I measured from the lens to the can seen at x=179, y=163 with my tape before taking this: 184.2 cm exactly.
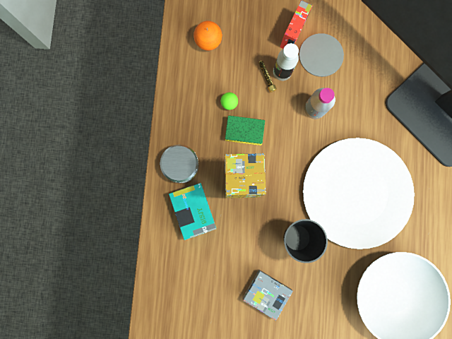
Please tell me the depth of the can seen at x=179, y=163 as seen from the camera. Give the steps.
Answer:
Distance = 184.2 cm (given)
Answer: 184.2 cm
